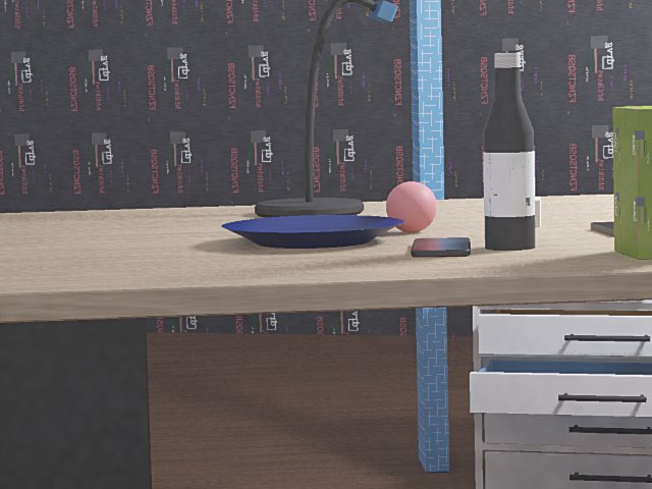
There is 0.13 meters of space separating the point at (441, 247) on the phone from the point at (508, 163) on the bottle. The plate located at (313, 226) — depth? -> 2.44 meters
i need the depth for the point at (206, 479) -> 3.92 meters
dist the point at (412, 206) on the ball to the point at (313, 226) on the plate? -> 0.14 meters
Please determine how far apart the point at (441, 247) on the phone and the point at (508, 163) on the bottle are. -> 0.13 meters
